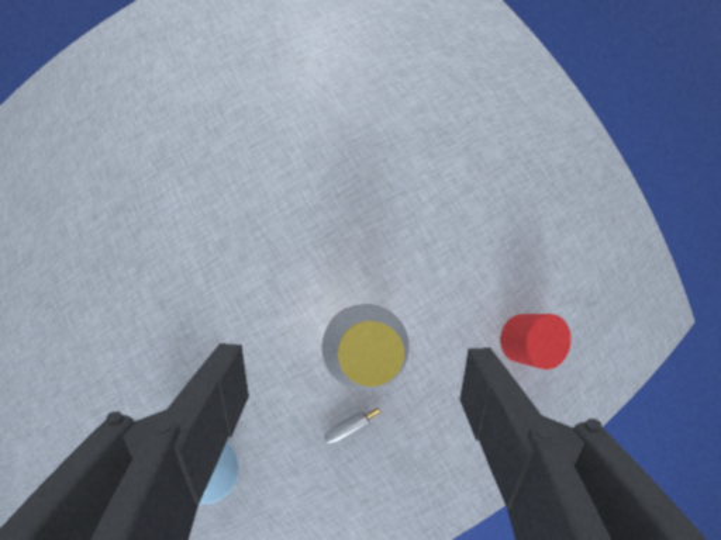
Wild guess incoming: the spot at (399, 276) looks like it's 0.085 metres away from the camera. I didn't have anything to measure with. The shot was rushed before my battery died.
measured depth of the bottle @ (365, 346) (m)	0.162
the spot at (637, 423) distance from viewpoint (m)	0.952
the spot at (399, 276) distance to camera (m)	0.267
